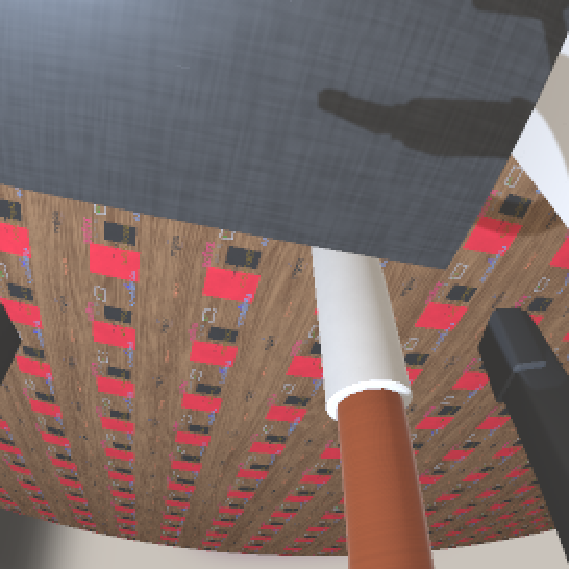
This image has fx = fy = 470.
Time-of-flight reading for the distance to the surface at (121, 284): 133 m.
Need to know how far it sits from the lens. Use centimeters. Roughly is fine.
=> Roughly 133 cm. The 133 m figure must have the wrong number or unit.
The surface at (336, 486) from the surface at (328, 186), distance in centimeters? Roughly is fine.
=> 251 cm
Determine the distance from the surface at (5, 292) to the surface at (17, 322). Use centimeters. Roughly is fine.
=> 15 cm
